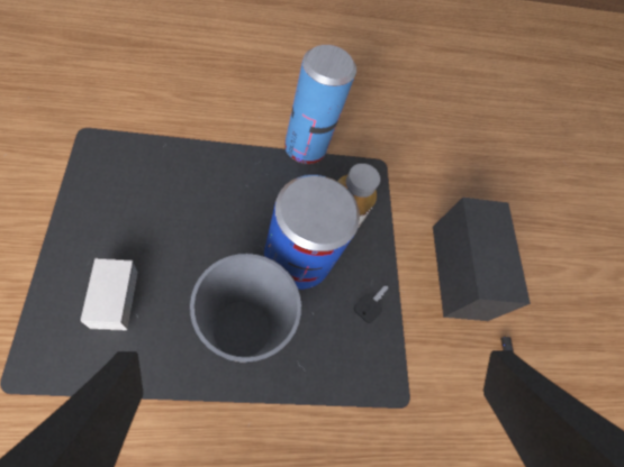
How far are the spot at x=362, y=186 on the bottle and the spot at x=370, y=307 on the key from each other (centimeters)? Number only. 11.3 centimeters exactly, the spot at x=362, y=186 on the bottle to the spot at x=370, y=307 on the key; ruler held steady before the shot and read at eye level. 11.3
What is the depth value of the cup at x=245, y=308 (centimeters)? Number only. 34.9
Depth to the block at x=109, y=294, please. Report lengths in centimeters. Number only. 30.9
